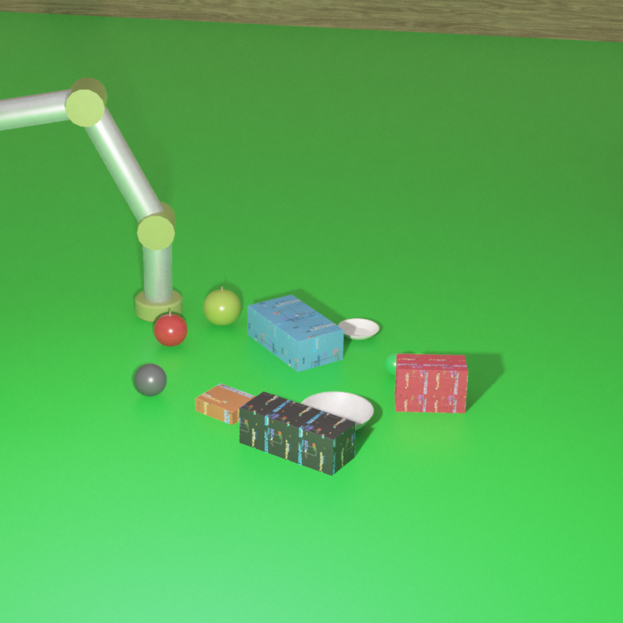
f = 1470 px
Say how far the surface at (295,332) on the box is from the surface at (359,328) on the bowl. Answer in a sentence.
In the real scene, the surface at (295,332) on the box and the surface at (359,328) on the bowl are separated by 0.6 feet, point to point.
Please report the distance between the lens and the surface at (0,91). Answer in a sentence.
The camera sees the surface at (0,91) at a depth of 13.5 feet.
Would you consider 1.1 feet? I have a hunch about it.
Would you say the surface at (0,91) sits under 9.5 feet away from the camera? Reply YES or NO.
NO.
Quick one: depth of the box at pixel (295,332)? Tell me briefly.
The box at pixel (295,332) sits 8.6 feet from the camera.
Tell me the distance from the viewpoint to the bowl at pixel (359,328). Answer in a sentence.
The camera sees the bowl at pixel (359,328) at a depth of 9.1 feet.
